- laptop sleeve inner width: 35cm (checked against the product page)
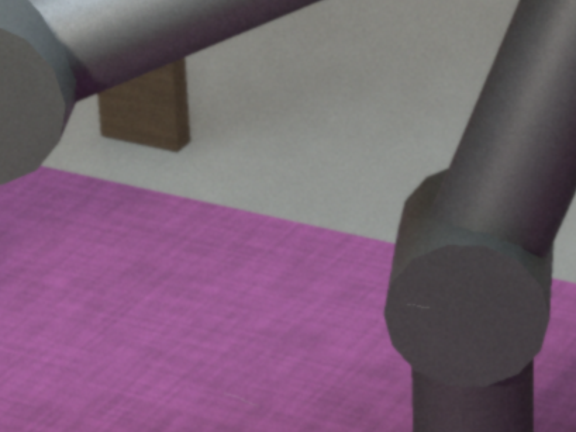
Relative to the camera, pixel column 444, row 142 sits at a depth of 365.5cm.
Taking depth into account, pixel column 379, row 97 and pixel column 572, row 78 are 258.8cm apart.
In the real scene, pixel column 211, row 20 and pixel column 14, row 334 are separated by 44.8cm, point to point.
